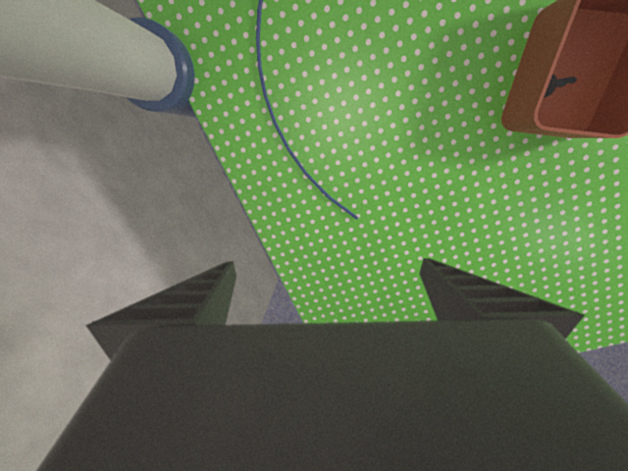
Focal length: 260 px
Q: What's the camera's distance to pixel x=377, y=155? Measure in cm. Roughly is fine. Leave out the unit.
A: 32
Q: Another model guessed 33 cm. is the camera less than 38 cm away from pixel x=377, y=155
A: yes
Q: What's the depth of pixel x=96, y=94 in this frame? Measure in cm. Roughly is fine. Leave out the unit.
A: 55
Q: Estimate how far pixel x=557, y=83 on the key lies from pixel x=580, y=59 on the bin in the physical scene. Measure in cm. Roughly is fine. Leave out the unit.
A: 3
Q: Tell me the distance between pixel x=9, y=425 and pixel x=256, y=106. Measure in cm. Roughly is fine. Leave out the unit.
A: 45
